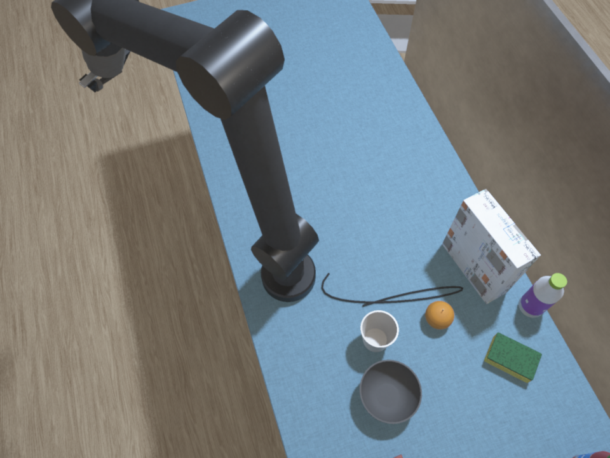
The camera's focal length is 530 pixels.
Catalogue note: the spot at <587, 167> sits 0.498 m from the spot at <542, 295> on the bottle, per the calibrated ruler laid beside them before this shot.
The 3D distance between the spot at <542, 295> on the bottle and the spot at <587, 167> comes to 0.498 m.
